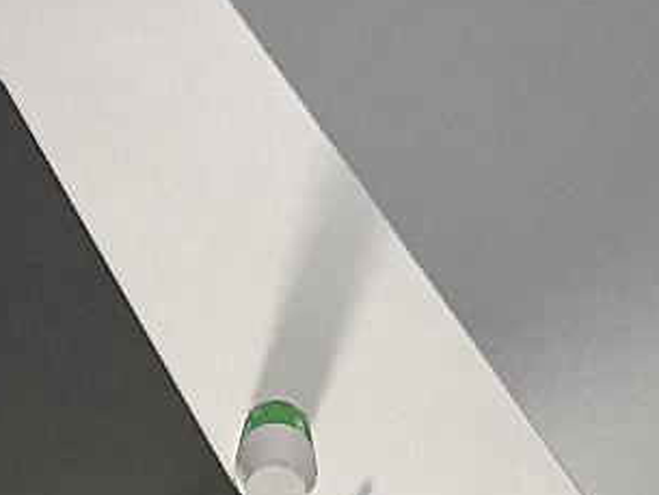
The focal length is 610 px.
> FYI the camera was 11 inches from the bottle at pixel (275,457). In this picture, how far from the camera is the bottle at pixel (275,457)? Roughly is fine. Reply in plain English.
11 inches from the camera.
